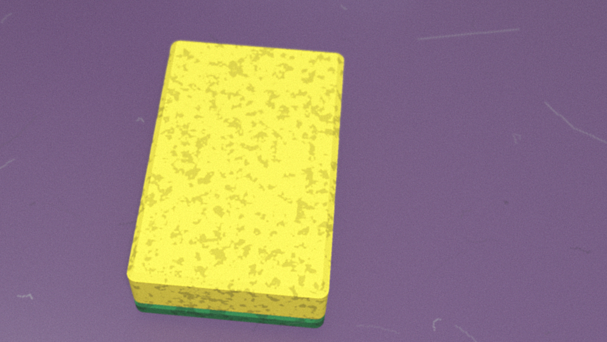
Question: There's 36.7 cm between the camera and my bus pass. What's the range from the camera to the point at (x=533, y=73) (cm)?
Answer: About 33.4 cm from the camera.

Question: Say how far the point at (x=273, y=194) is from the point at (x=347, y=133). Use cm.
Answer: I get 5.3 cm.

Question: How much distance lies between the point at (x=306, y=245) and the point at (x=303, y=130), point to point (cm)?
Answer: That's roughly 4 cm.

